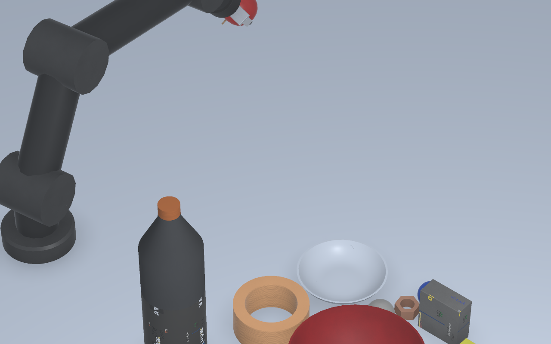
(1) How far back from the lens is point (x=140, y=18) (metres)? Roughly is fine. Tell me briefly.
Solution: Roughly 2.8 metres.
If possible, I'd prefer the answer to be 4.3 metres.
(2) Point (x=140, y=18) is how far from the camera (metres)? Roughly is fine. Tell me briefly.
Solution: 2.8 metres from the camera.
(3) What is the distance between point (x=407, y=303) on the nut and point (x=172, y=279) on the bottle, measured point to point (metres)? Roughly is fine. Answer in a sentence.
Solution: That's roughly 0.4 metres.
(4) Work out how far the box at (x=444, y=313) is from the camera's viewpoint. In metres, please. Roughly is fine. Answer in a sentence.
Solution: That's 2.7 metres.
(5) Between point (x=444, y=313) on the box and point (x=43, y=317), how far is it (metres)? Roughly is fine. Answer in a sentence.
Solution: My estimate is 0.6 metres.
